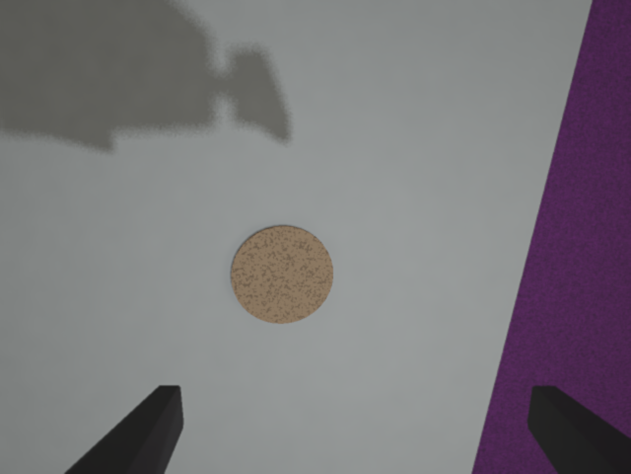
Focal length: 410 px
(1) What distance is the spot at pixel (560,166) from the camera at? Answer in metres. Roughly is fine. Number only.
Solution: 1.26
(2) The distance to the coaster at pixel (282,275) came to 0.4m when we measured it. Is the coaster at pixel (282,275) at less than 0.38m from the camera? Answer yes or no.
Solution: No
